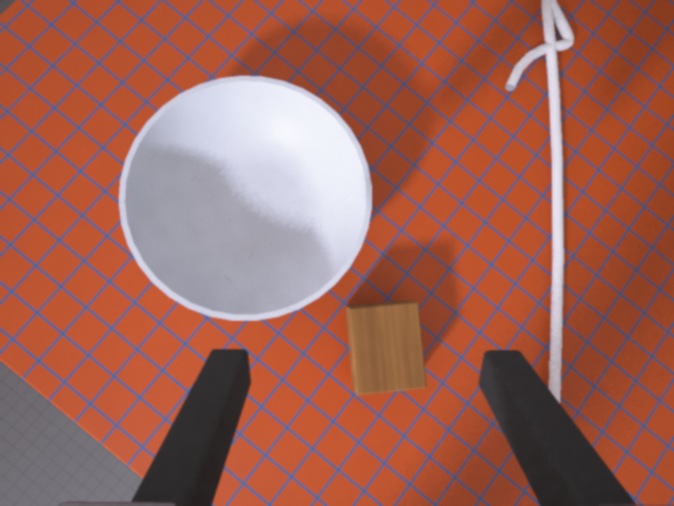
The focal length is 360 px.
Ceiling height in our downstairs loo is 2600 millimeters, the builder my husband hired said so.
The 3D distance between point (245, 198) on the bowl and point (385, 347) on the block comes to 120 millimeters.
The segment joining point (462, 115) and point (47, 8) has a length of 273 millimeters.
